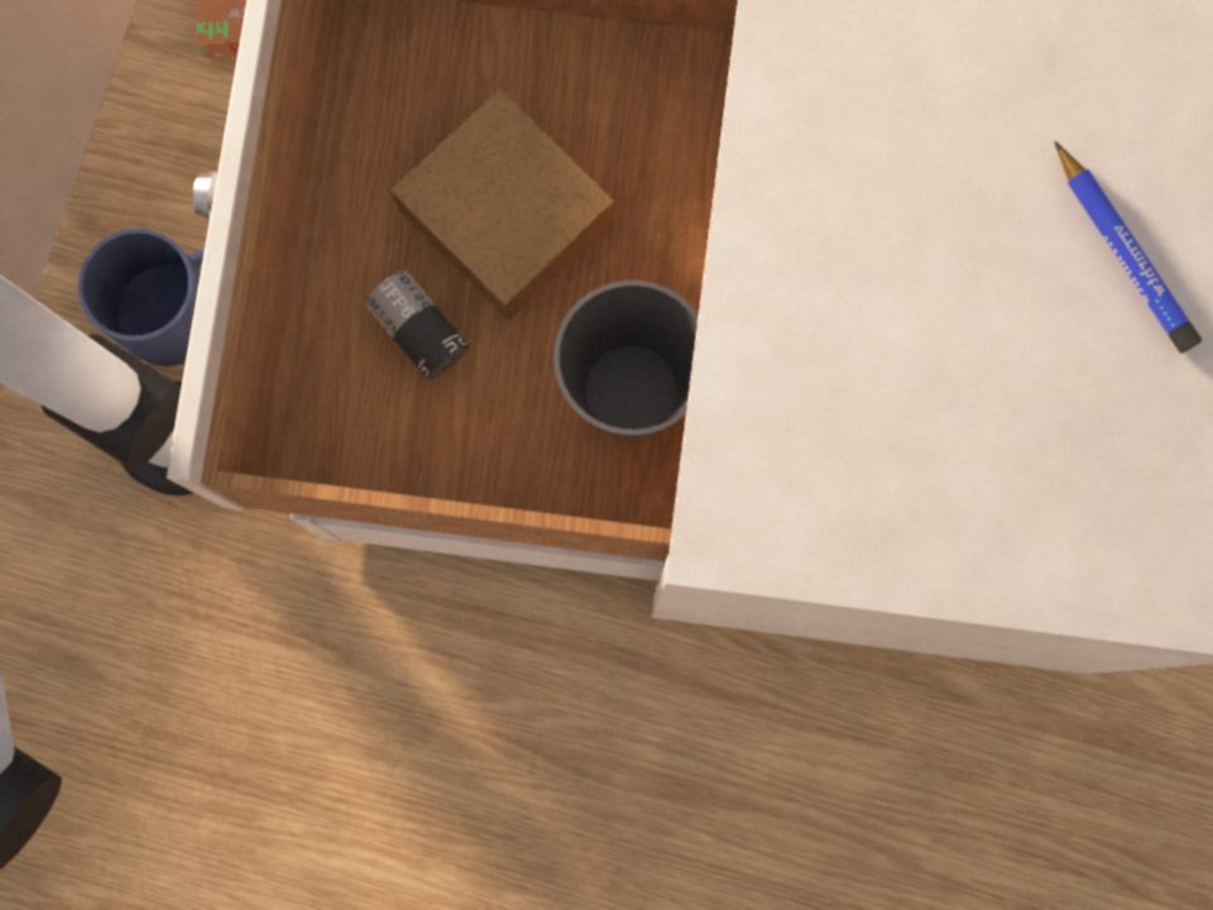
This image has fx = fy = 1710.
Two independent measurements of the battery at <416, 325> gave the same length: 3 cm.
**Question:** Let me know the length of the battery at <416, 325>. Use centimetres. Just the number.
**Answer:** 3

